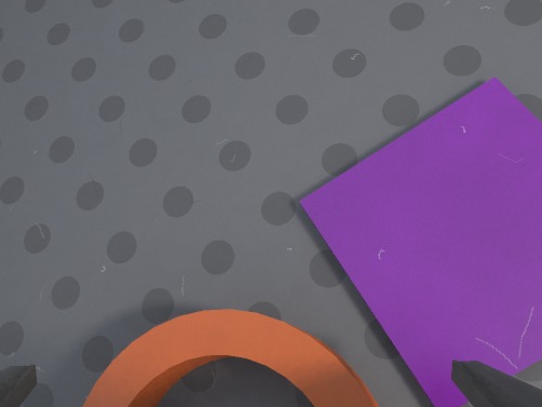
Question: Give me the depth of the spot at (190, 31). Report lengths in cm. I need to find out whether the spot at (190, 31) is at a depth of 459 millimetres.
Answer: 22.9 cm.

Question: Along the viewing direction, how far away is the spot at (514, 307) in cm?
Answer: 16 cm, roughly.

